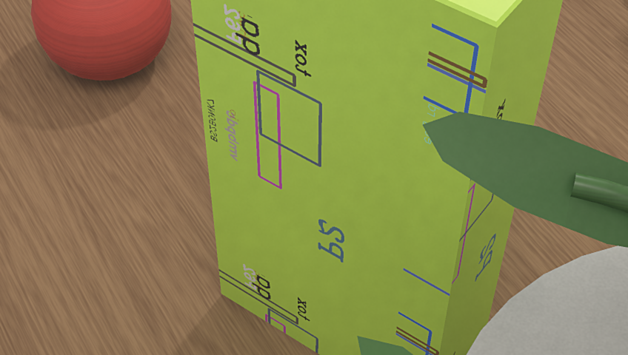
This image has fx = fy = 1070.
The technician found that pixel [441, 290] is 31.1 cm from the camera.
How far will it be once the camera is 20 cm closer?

11.1 cm.

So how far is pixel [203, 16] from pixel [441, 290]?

10.4 cm.

